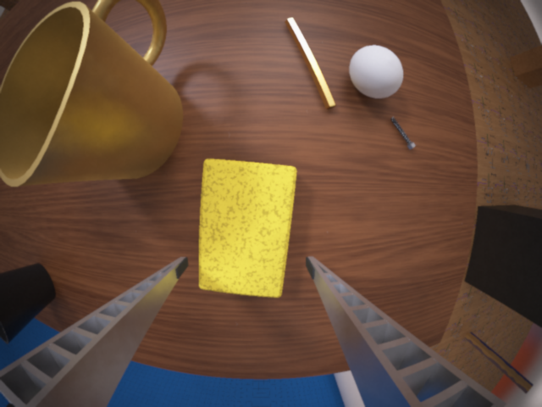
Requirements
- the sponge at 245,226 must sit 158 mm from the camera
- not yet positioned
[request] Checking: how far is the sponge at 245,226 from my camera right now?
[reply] I'd estimate 131 mm.
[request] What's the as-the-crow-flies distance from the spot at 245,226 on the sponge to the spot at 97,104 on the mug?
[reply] About 101 mm.
